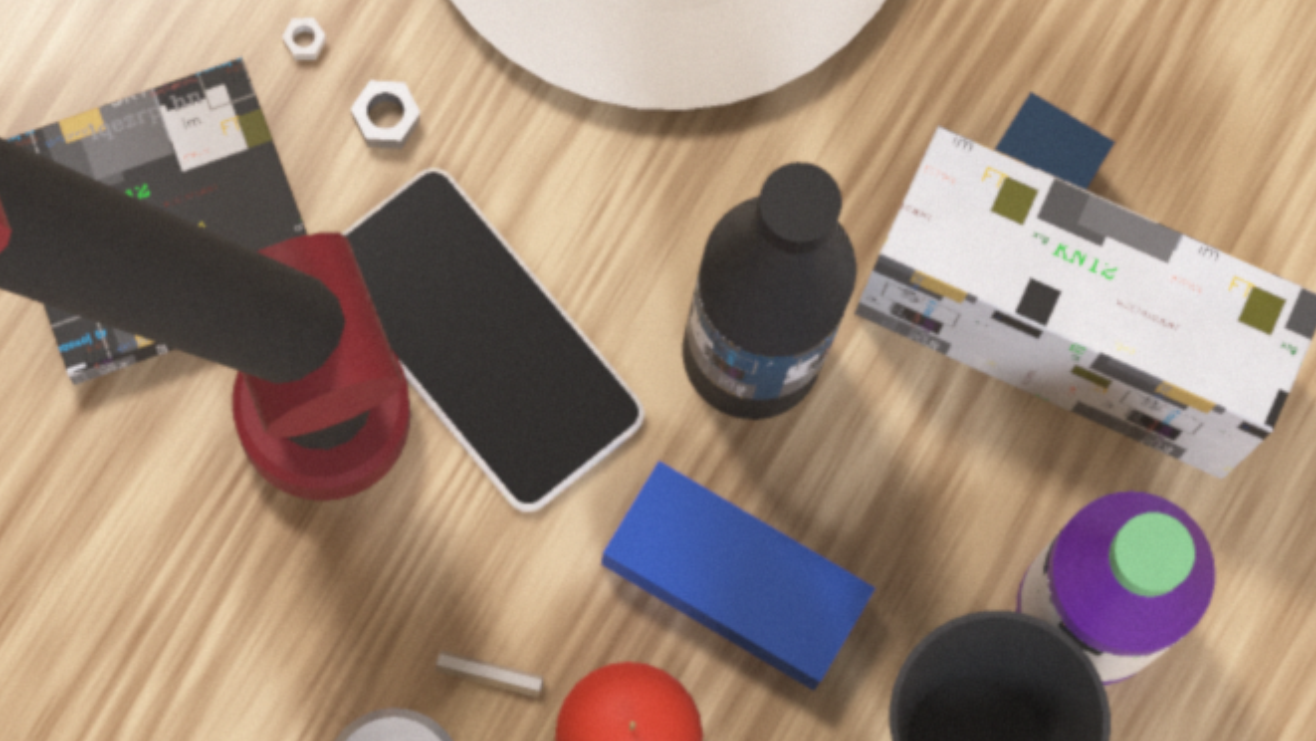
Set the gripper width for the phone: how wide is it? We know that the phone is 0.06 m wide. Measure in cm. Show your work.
True size ≈ 6.0 cm (your figure)
So the width is 6.0 cm.
